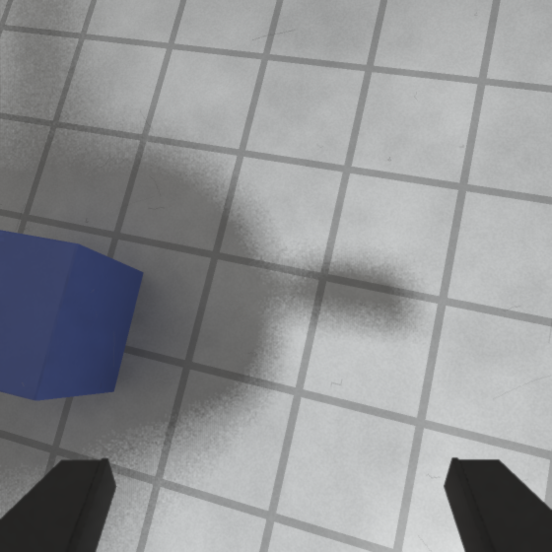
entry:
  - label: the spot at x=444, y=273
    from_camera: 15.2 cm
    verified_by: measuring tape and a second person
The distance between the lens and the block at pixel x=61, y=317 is 12.6 cm.
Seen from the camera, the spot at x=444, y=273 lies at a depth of 15.2 cm.
